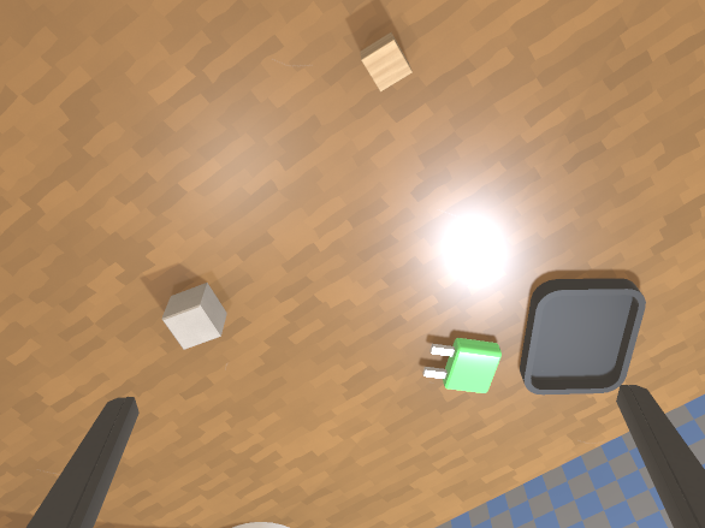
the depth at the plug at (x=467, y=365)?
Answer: 460mm
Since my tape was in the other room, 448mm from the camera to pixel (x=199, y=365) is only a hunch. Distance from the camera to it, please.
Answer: 474mm
